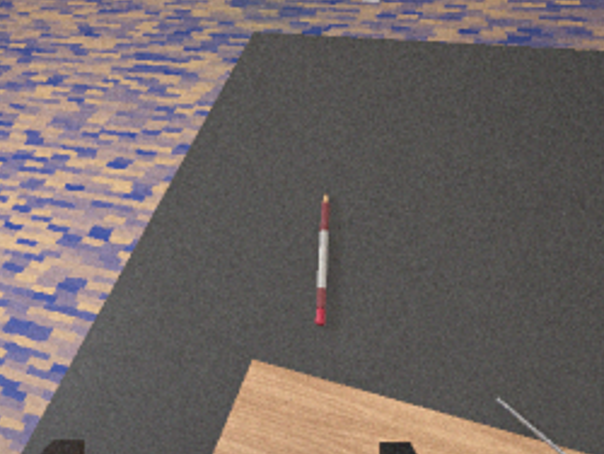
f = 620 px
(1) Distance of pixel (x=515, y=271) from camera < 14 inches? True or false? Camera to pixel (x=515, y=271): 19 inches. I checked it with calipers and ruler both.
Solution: false
